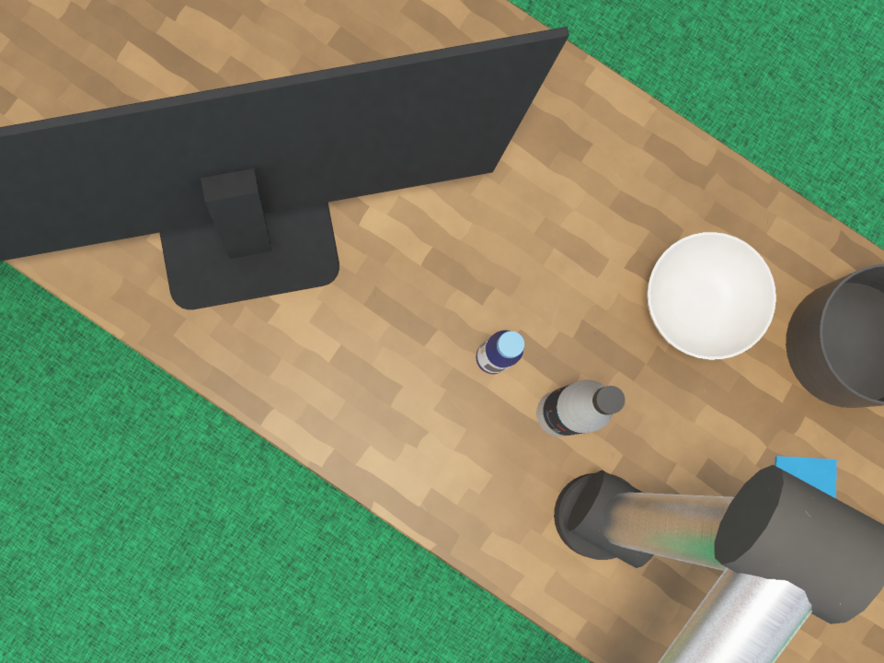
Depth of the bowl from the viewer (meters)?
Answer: 1.303
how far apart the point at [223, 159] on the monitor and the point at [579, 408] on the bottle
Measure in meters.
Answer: 0.472
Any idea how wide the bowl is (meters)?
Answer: 0.155
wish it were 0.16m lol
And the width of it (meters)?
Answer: 0.155
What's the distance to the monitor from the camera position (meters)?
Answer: 0.988
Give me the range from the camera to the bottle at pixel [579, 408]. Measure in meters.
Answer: 1.126
